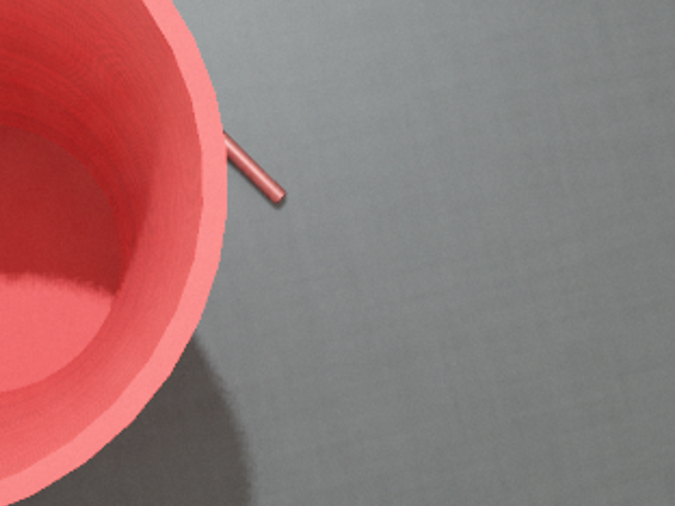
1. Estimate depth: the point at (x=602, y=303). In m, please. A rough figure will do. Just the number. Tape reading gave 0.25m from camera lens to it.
0.25
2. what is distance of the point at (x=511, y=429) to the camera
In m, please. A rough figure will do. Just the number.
0.25
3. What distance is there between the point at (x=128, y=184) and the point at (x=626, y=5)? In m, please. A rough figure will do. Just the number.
0.11
